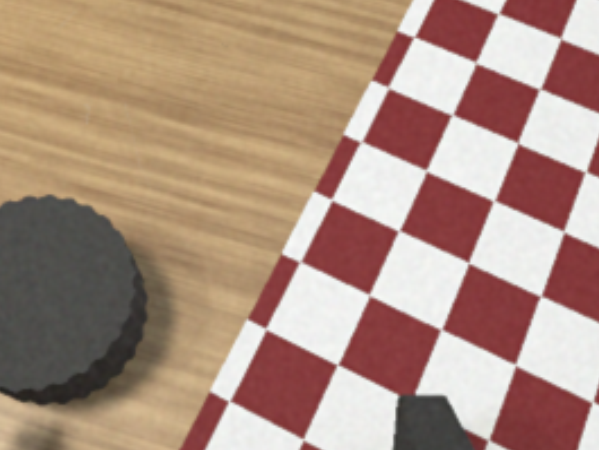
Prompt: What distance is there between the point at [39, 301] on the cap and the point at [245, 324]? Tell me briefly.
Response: roughly 1.7 in

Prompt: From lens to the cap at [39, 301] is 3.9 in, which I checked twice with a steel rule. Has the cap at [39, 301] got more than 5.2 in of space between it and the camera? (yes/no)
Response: no

